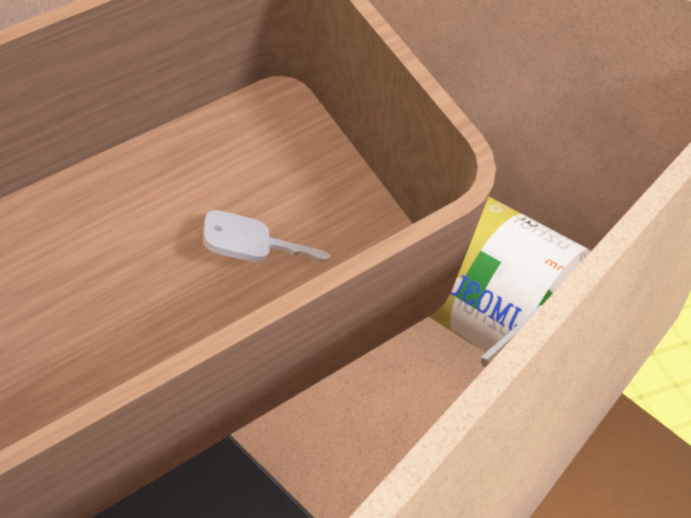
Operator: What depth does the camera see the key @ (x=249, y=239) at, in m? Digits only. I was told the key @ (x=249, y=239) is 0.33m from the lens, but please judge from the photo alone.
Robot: 0.316
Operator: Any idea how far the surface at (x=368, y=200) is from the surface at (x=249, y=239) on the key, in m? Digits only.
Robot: 0.056
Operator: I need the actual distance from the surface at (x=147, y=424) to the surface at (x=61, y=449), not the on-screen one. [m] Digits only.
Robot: 0.028
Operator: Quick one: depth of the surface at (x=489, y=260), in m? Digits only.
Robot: 0.373
